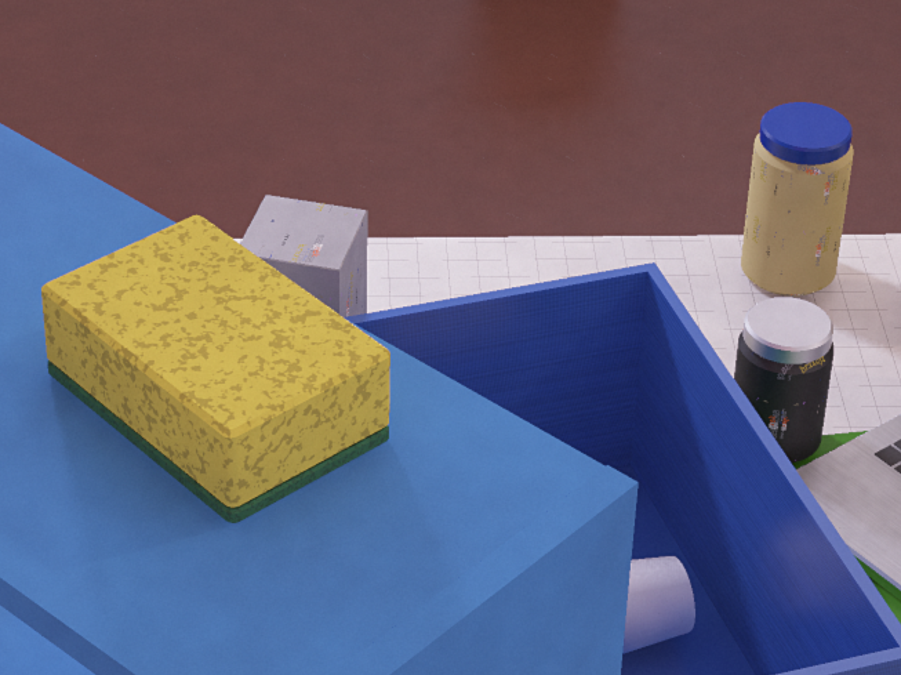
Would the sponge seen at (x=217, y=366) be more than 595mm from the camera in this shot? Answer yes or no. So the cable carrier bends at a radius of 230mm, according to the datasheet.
Yes.
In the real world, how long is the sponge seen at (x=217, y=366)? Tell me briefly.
I'd put the sponge seen at (x=217, y=366) at 116mm.
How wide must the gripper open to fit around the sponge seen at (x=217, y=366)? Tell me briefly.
Something like 79mm.
